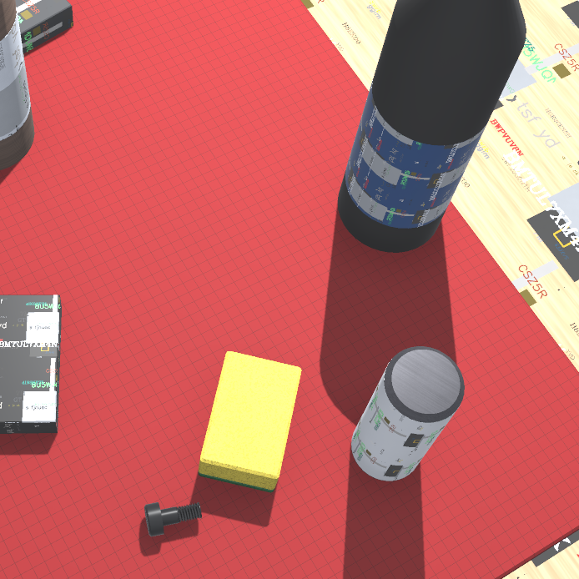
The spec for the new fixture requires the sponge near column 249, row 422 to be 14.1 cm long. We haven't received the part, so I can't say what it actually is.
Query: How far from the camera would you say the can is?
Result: About 70.5 cm.
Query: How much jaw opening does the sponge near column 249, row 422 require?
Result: About 5.6 cm.
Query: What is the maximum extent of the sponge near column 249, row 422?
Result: About 9.3 cm.
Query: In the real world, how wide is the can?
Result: About 5 cm.
